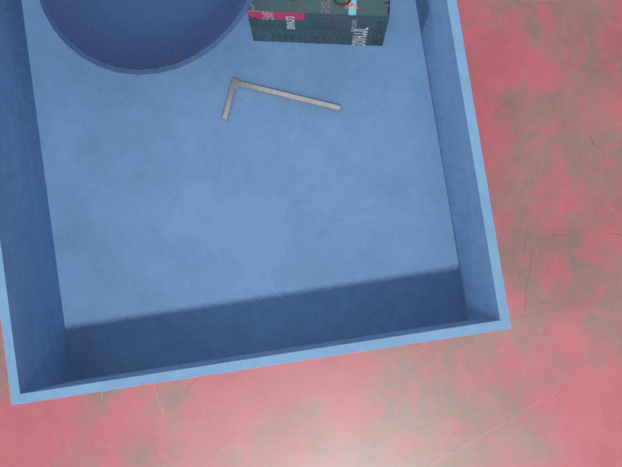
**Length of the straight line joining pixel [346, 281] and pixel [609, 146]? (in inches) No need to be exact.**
7 inches

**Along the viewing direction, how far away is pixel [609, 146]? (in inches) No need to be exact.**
27 inches

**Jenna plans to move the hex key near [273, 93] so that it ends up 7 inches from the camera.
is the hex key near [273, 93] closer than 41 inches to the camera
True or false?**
true

